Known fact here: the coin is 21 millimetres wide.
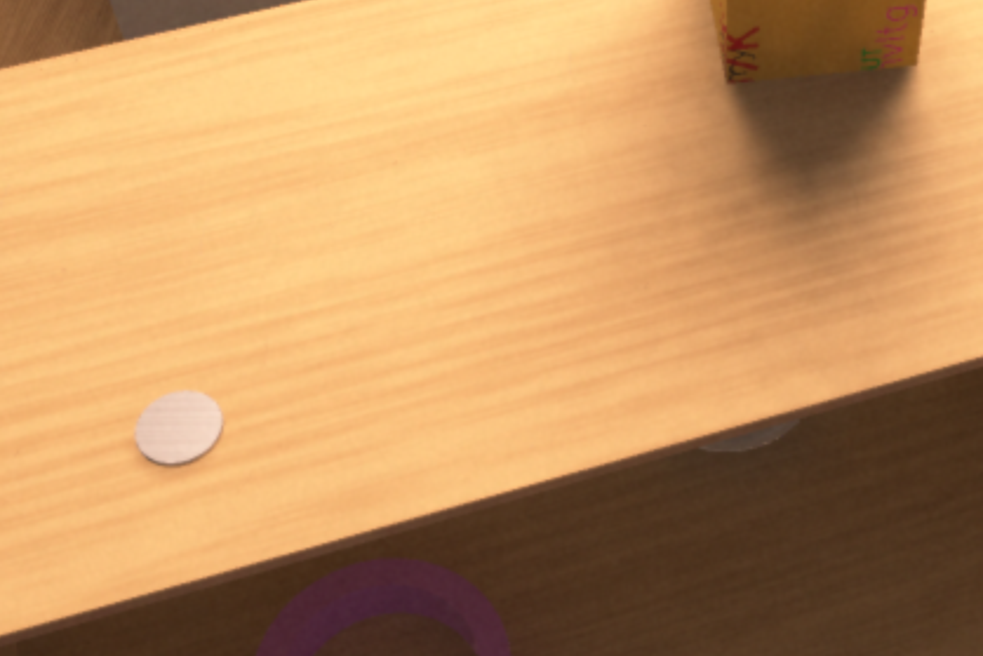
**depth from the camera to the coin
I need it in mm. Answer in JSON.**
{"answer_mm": 421}

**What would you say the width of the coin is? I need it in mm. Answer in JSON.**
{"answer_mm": 21}

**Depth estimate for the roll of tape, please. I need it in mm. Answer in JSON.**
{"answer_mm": 603}

